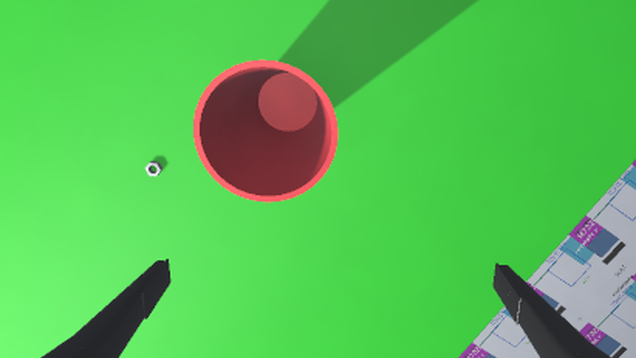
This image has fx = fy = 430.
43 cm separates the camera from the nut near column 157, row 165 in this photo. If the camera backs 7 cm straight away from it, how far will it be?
50 cm
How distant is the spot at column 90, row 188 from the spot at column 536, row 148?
Around 45.4 cm
